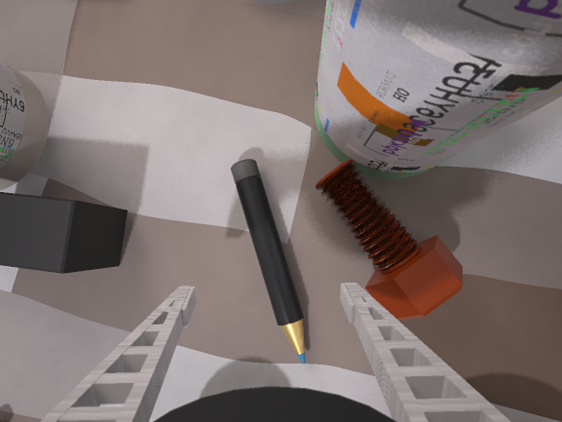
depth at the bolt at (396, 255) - 5 inches
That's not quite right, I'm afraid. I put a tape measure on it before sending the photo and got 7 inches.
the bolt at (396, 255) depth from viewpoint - 7 inches
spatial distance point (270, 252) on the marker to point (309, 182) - 2 inches
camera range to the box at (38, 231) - 6 inches
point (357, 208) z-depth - 7 inches
